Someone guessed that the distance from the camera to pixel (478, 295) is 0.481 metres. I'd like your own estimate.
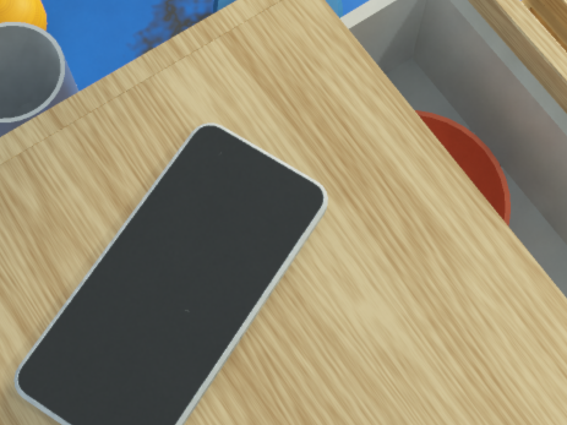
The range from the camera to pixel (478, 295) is 0.431 metres.
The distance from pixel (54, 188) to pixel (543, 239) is 0.287 metres.
